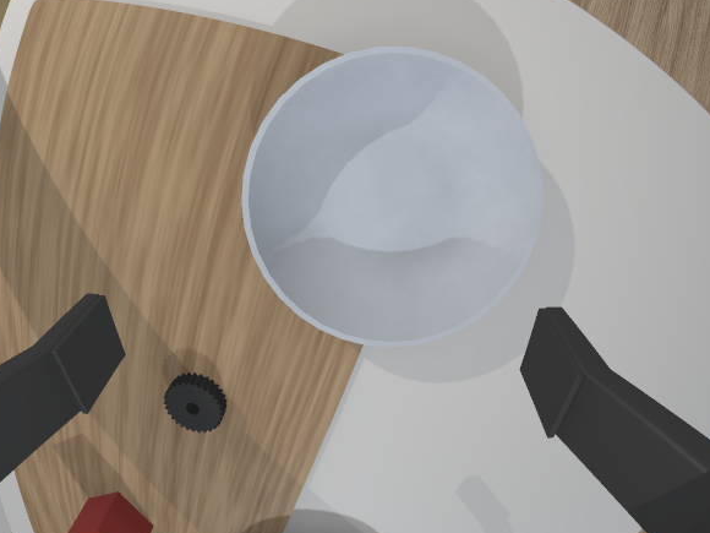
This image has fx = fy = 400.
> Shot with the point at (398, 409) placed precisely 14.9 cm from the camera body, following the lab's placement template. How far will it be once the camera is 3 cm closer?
That comes to 11.9 cm.
